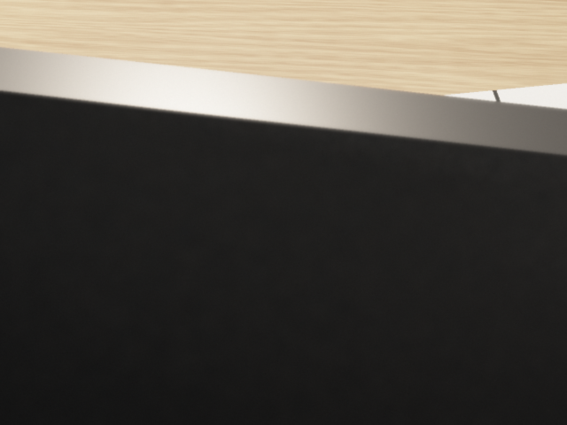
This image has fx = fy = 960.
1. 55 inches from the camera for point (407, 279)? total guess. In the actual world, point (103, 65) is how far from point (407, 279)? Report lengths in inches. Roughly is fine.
They're about 2 inches apart.
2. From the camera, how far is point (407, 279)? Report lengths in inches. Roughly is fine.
Maybe 6 inches.
